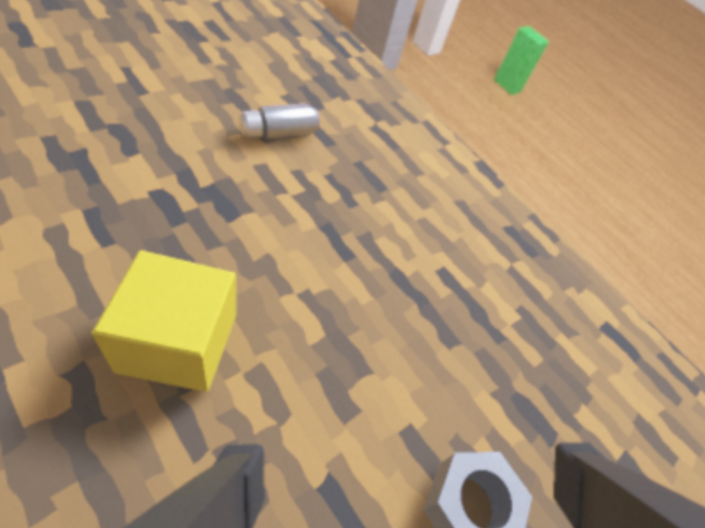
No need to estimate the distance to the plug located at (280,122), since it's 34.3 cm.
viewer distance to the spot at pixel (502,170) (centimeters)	184.9
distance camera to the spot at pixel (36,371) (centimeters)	23
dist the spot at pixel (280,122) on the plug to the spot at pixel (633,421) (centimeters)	31.9
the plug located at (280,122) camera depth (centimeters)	34.3
